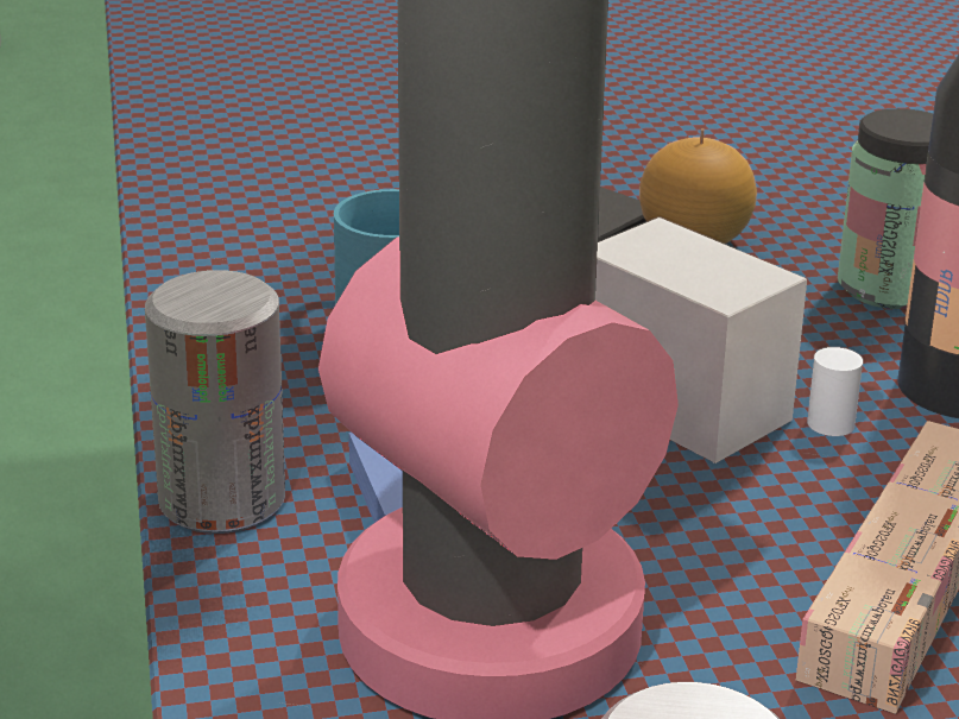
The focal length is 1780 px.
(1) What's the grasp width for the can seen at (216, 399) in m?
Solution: 0.065 meters
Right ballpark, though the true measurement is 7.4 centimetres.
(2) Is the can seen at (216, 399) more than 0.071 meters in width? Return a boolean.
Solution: True
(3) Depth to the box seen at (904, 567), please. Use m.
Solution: 0.965 meters
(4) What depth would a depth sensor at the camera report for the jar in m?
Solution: 1.297 meters
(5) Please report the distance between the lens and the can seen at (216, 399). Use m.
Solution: 1.004 meters
